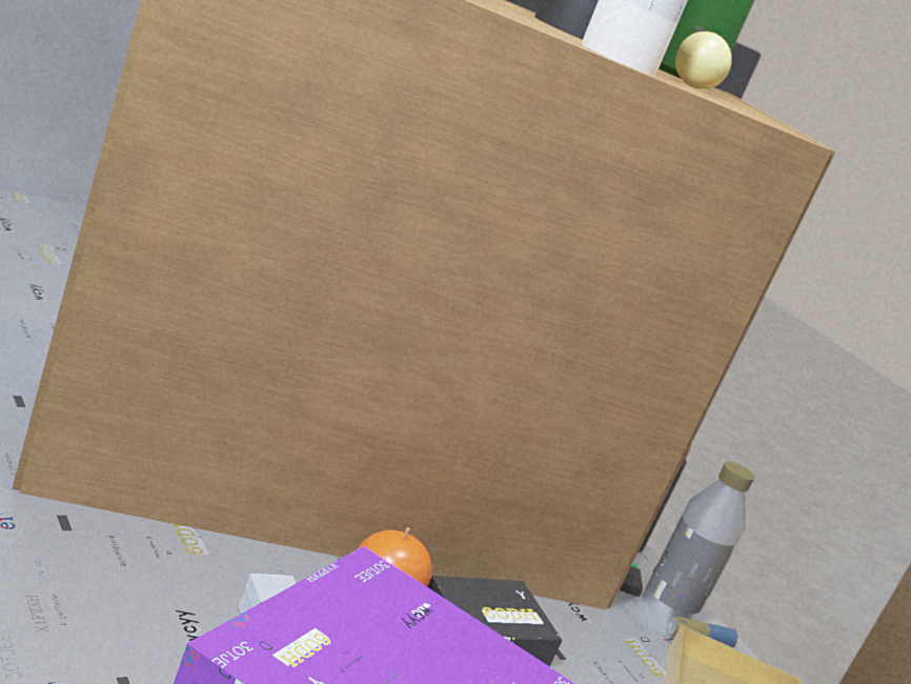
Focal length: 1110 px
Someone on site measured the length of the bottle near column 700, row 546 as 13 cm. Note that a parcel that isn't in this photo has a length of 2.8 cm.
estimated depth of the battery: 80.9 cm
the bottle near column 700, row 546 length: 13 cm
